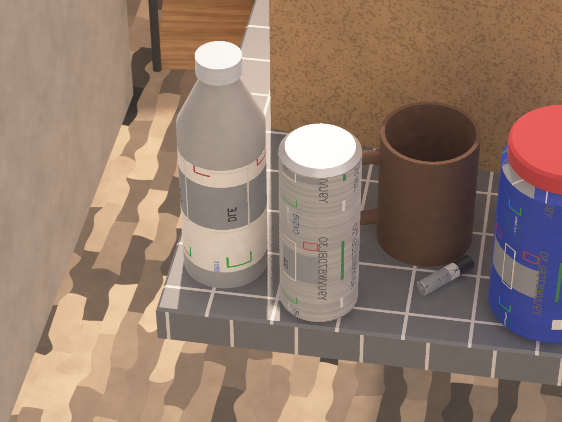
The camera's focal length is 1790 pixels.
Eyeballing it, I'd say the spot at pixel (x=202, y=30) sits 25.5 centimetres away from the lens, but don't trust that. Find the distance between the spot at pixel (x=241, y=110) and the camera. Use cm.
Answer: Approx. 114.7 cm.
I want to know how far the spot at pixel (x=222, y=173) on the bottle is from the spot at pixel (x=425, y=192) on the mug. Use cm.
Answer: Approx. 14 cm.
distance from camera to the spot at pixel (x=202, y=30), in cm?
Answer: Approx. 269.7 cm.
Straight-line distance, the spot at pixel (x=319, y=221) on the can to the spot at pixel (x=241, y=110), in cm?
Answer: Approx. 8.7 cm.
